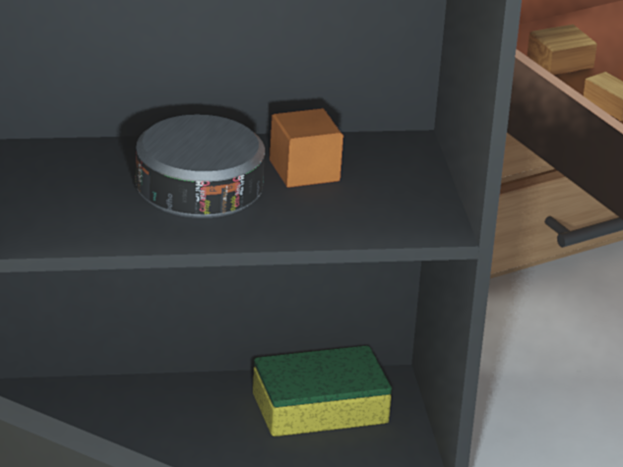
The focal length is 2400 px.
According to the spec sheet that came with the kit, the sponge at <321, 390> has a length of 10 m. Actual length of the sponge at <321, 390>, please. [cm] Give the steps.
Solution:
10 m can't be right, so I'll go by the picture.
Depth ~ 171.1 cm
Endpoints: (255, 398), (388, 383)
Span in the image = sqrt((388 - 255)**2 + (398 - 383)**2) = 134 px
Physical span = depth * span in the image / focal length = 171.1 * 134 / 2400 = 9.6 cm
